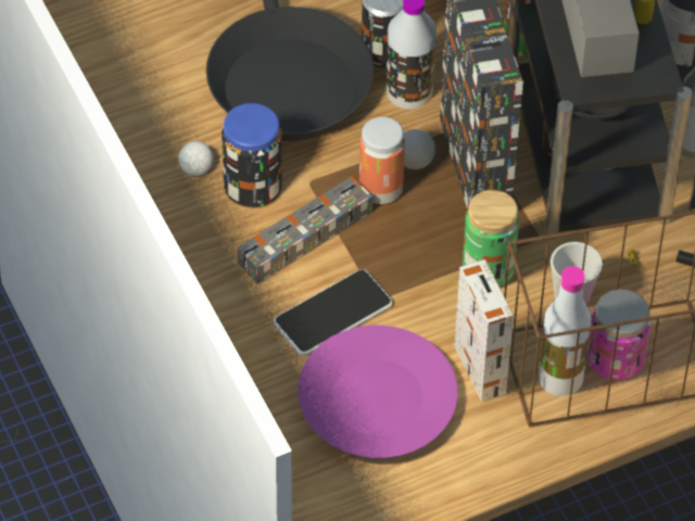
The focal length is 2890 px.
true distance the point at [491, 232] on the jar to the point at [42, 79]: 0.64 m.
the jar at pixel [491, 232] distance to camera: 3.86 m.
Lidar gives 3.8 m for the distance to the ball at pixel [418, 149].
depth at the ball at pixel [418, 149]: 3.8 m.
